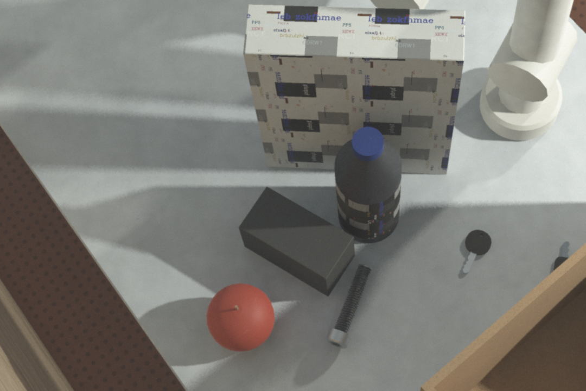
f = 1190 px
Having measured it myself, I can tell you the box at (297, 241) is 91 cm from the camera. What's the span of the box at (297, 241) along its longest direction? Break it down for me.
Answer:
Distance from the camera = 91.0 cm, as given
Endpoints: (249, 211), (345, 269)
Apparent size = √((345 - 249)² + (269 - 211)²) = 112 px
Actual size = distance from the camera × apparent size / focal length = 91.0 × 112 / 1190 = 8.6 cm
